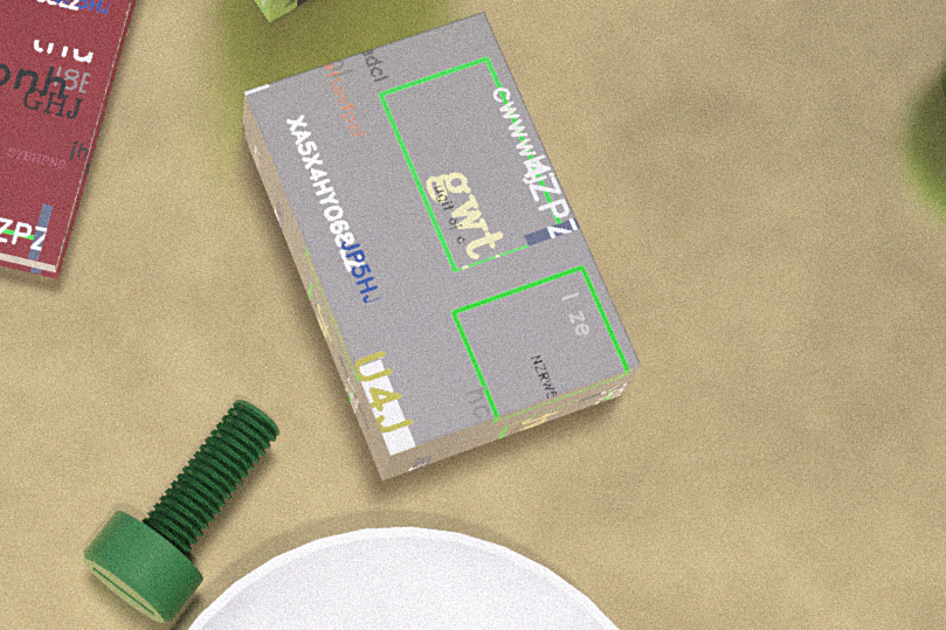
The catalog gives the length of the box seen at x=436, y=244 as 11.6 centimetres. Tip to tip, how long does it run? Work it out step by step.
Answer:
Physical span = 11.6 cm (as stated)
So the length is 11.6 cm.
